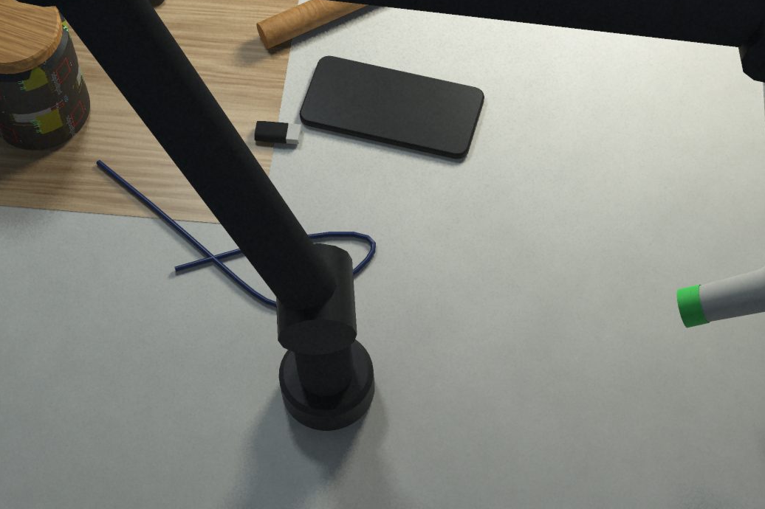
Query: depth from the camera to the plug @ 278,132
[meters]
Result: 1.55 m
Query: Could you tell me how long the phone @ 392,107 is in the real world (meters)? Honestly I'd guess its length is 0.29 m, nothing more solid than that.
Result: 0.15 m
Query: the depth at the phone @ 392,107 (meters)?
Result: 1.56 m
